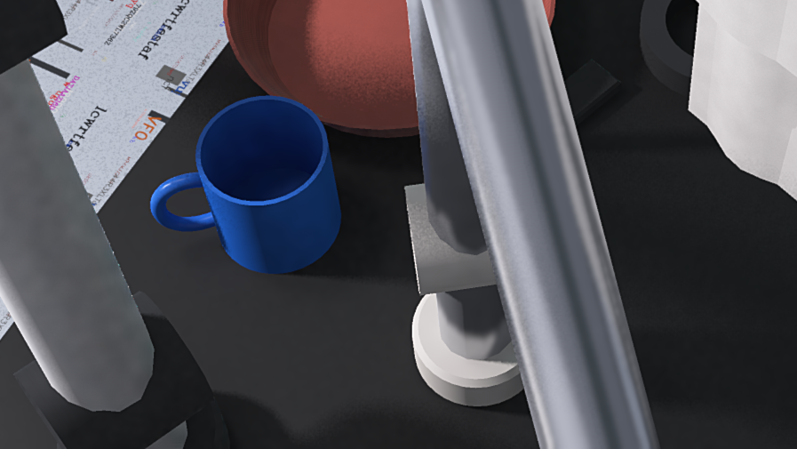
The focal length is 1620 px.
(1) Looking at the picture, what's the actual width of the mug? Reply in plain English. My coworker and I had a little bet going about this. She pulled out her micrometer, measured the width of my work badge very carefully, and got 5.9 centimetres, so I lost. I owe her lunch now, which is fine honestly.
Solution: Maybe 10.8 centimetres.
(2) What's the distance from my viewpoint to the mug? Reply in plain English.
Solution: Its depth is about 112.4 centimetres.
